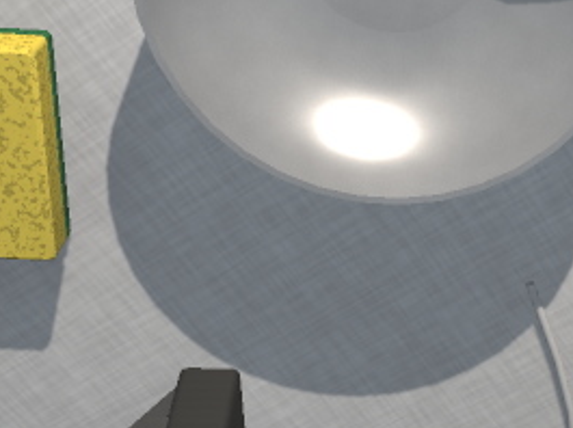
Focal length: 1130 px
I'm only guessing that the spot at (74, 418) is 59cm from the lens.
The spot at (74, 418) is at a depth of 58.2cm.
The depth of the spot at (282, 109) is 46.5cm.
